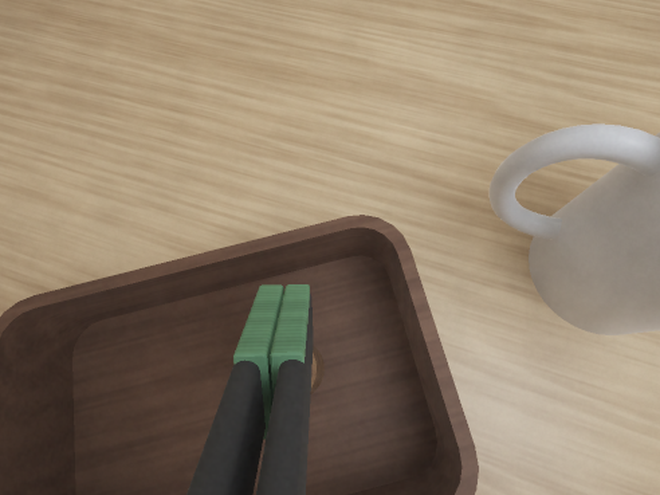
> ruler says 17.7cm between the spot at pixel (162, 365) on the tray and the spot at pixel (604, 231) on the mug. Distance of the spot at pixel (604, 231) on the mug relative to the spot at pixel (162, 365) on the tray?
It comes to 17.7cm.
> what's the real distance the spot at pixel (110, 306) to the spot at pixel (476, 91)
It comes to 20.6cm.
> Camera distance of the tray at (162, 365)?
The camera is 16.5cm from the tray at (162, 365).
